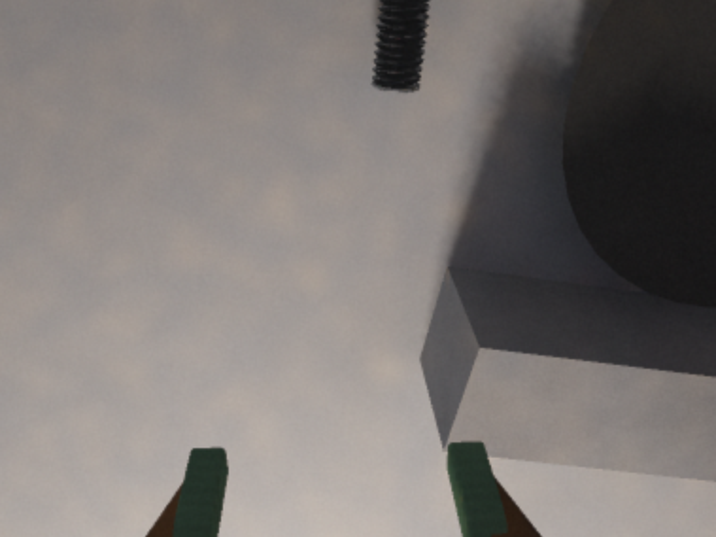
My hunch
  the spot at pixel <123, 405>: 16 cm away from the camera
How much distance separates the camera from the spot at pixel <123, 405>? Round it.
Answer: ~28 cm
